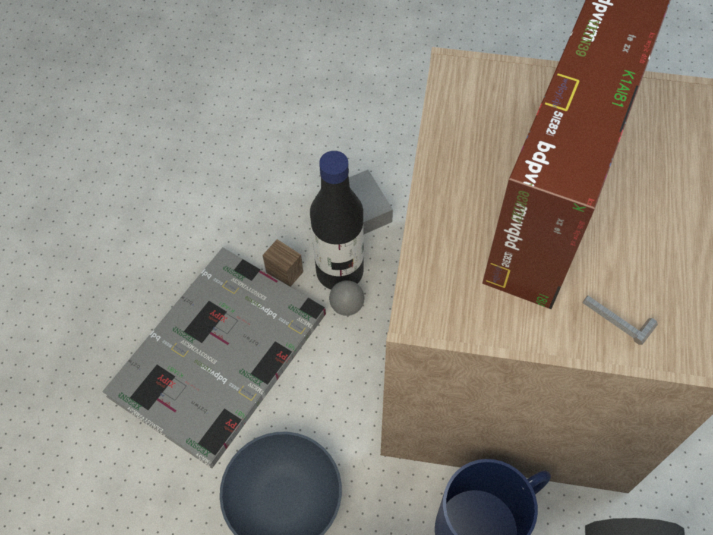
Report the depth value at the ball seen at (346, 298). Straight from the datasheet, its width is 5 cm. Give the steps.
Actual size = 5.0 cm, as given
Opposite edges: (329, 298), (363, 298)
Size in the image = 363 - 329 = 34 px
Focal length ~ 860 px
Distance = focal length * actual size / size in the image = 860 * 5.0 / 34 = 126.5 cm
